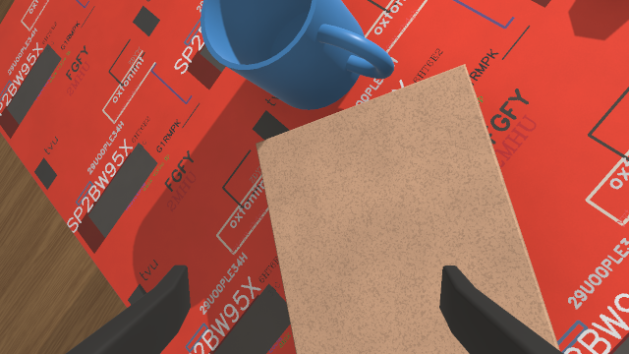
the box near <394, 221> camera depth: 240 millimetres
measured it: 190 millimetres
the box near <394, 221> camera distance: 190 millimetres
